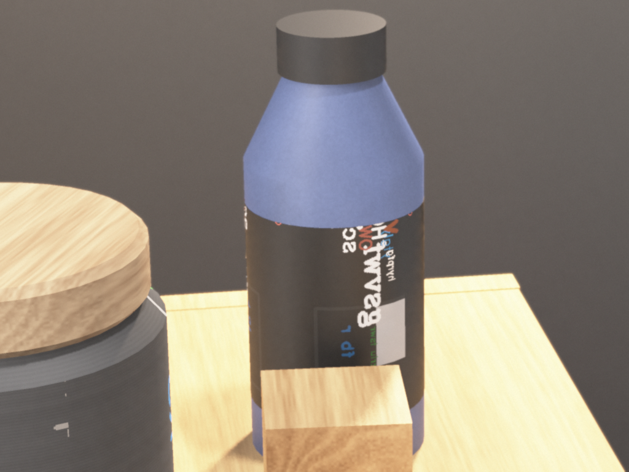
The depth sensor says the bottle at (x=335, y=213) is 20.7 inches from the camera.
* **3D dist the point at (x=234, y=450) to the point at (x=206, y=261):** 14.2 inches
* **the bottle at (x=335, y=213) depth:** 20.7 inches
